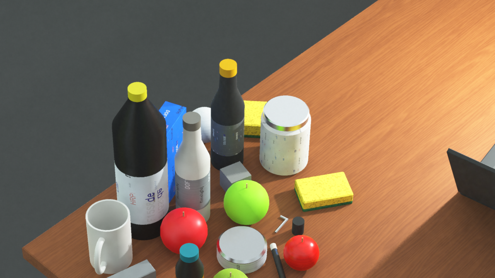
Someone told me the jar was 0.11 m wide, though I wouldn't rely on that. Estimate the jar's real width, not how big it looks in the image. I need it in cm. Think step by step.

Depth ~ 227.0 cm
Endpoints: (260, 133), (309, 137)
Span in the image = sqrt((309 - 260)**2 + (137 - 133)**2) = 49 px
Focal length ~ 1280 px
True span = depth * span in the image / focal length = 227.0 * 49 / 1280 = 8.7 cm
